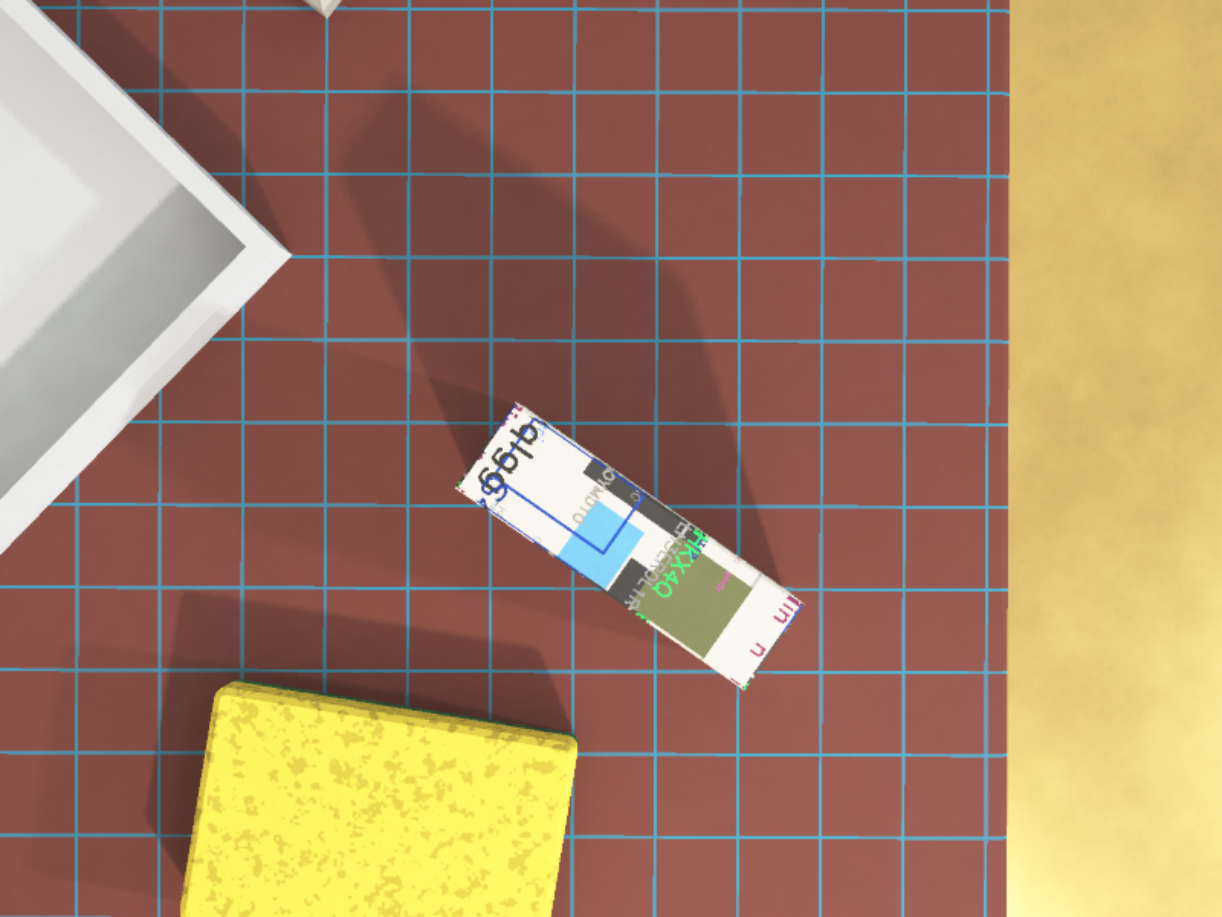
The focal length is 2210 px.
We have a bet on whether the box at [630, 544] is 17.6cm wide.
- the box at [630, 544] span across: 2.7cm
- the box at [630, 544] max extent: 9cm
